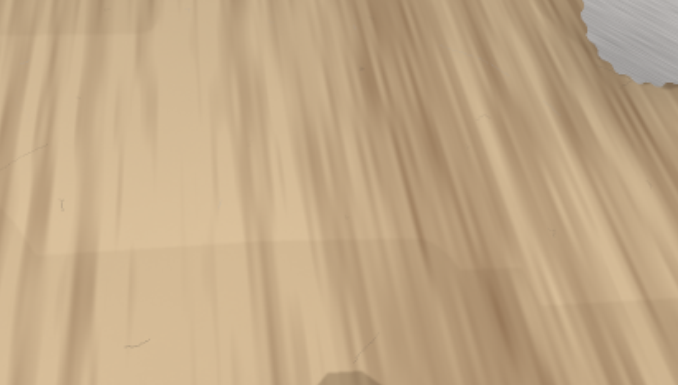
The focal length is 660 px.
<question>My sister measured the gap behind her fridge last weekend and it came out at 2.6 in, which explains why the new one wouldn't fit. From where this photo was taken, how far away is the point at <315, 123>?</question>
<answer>It's about 6.9 in away.</answer>
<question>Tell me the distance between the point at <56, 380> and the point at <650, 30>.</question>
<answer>The distance is about 6.1 in.</answer>
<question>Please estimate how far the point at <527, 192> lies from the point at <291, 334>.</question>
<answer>Around 2.5 in, point to point.</answer>
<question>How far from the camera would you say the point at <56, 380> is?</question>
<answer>It's about 5.5 in away.</answer>
